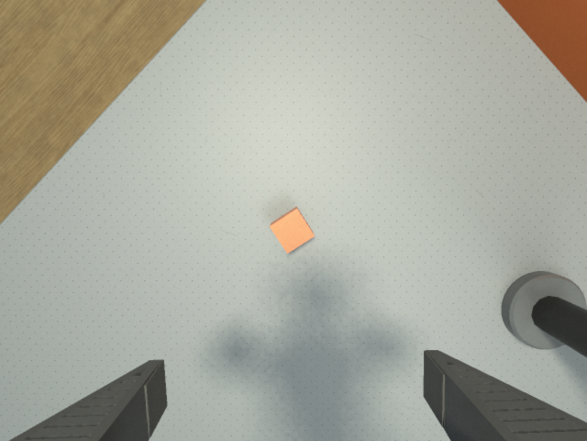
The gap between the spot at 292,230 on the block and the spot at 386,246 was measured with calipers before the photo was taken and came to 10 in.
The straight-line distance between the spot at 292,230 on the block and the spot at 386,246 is 10 in.
